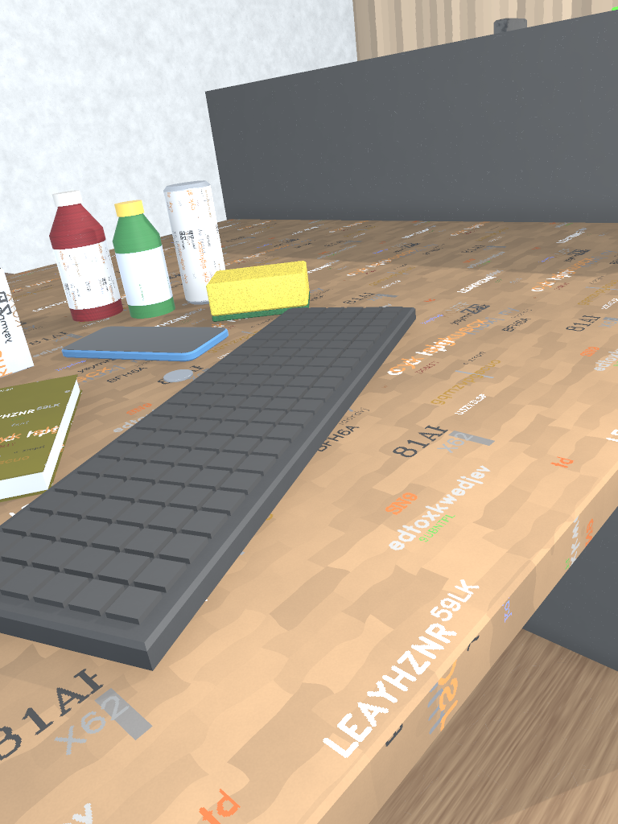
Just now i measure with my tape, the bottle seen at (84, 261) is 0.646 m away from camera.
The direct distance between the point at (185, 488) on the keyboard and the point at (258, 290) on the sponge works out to 0.331 m.
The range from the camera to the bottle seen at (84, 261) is 0.646 m.
